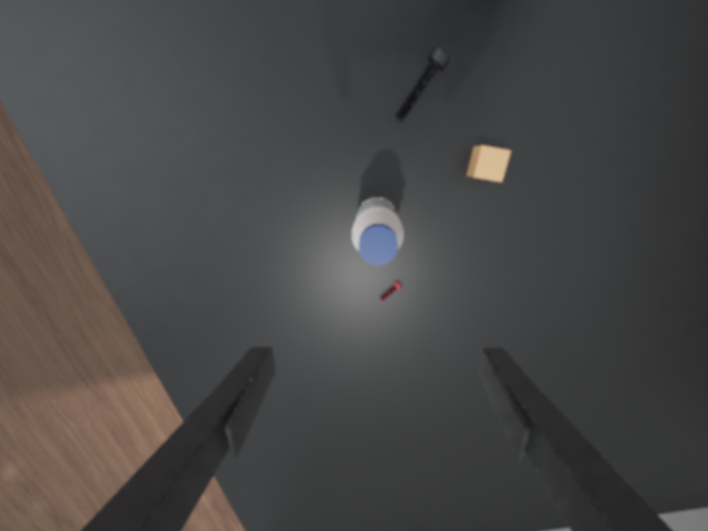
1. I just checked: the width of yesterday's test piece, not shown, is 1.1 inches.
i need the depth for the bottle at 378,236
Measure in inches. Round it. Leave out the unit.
10
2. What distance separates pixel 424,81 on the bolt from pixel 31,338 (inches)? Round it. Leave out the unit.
75
